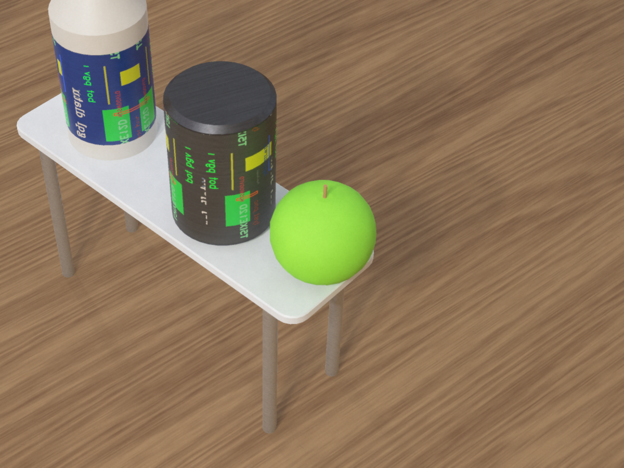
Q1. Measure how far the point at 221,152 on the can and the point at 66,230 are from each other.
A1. ~26.7 cm

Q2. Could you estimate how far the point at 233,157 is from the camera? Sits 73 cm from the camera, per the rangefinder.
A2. 73 cm

